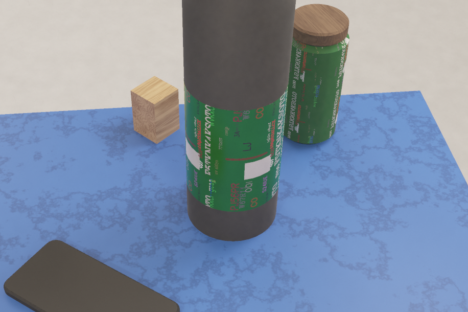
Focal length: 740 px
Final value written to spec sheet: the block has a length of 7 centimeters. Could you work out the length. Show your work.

True size = 7.0 cm (your figure)
There's nothing to calculate: the length is 7.0 cm.
